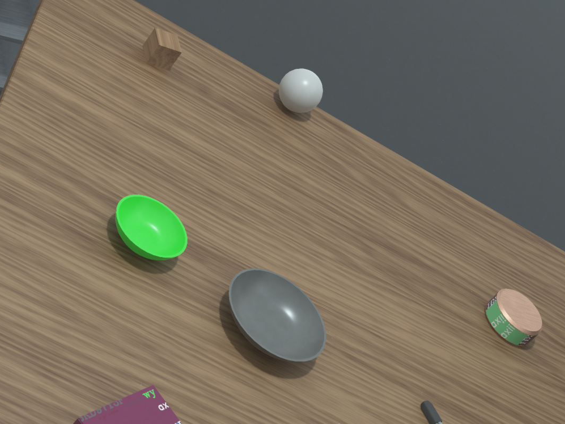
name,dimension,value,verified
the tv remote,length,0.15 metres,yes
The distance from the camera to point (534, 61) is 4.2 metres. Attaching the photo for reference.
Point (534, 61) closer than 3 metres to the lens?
Nope.
